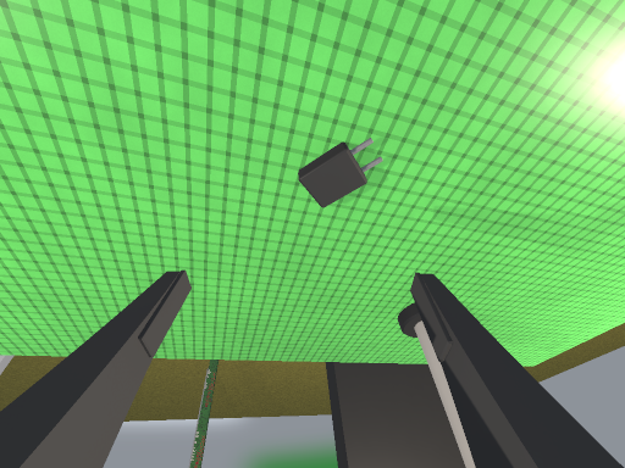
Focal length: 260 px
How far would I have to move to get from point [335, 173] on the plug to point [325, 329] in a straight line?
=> Around 29.3 centimetres.
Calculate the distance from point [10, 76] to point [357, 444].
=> Around 146.7 centimetres.
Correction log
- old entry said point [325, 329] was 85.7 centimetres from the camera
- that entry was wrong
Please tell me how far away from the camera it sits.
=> Around 42.2 centimetres.
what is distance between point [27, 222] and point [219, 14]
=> Around 24.5 centimetres.
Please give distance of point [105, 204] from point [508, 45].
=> Around 32.7 centimetres.
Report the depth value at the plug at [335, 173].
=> Around 21 centimetres.
